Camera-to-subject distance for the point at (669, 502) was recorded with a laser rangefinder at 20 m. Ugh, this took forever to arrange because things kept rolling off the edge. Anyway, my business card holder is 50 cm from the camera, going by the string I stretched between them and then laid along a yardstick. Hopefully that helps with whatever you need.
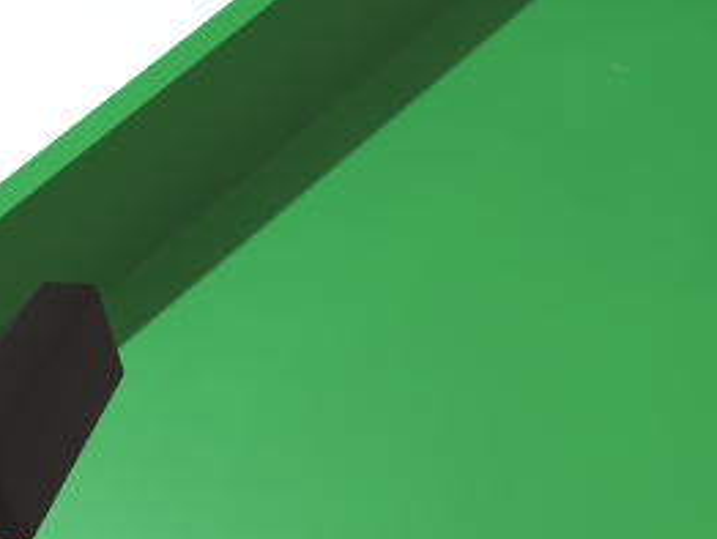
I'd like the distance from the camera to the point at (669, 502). I think there's been a mix-up: it looks like 20 cm, not 20 m.
